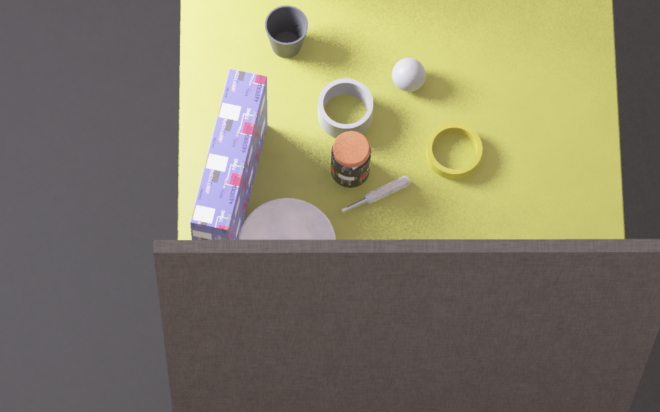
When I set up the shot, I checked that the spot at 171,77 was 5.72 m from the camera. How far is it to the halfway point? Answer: 2.86 m
